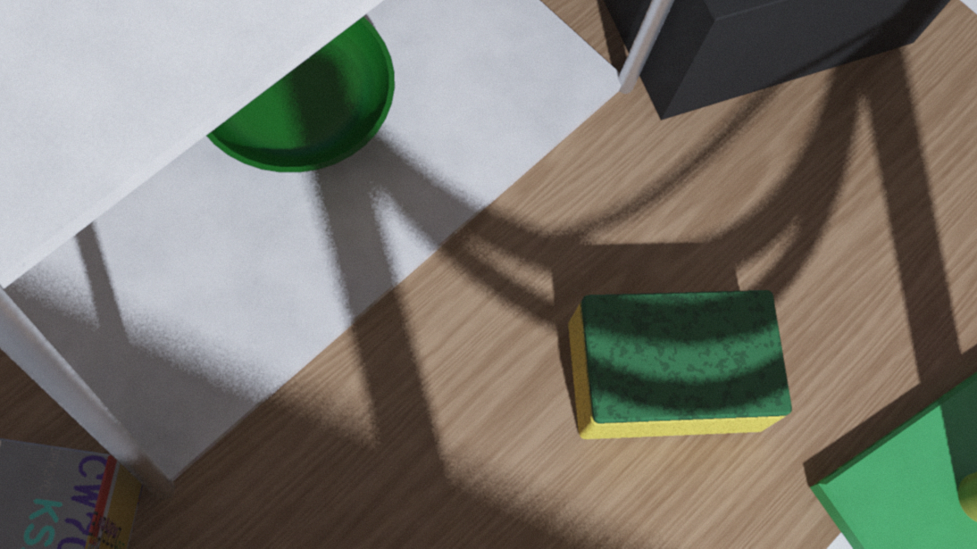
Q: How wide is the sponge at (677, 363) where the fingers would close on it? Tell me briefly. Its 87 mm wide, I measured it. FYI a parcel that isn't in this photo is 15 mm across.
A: According to the information above, 87 mm.
